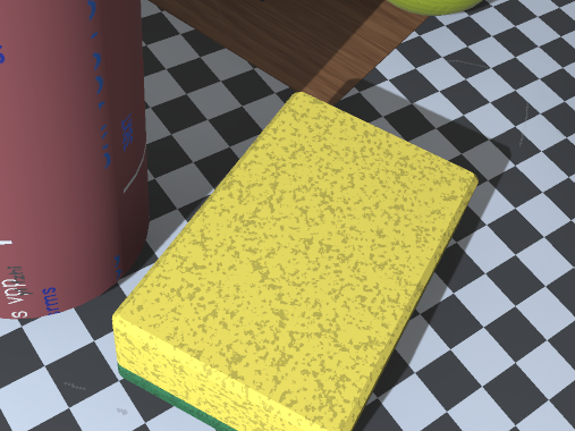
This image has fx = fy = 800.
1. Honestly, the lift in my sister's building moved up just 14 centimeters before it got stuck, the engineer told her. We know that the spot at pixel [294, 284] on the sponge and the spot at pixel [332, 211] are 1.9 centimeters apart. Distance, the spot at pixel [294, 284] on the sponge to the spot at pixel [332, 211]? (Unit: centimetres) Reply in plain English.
The Euclidean distance from the spot at pixel [294, 284] on the sponge to the spot at pixel [332, 211] measures 1.9 cm.
